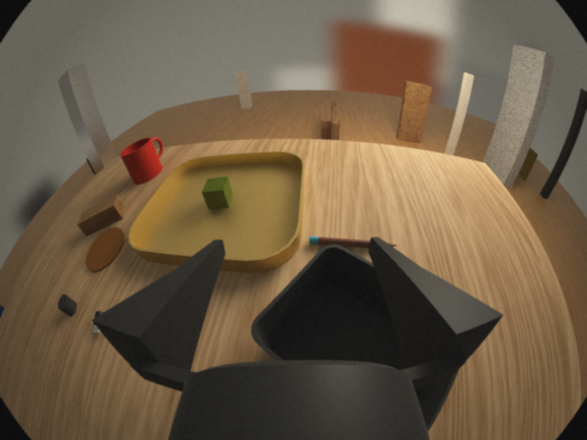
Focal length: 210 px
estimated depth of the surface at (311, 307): 19.7 centimetres
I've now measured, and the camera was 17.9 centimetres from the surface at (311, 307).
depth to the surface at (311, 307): 17.9 centimetres
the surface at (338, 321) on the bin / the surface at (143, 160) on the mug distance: 42.7 centimetres
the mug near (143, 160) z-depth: 33.4 centimetres
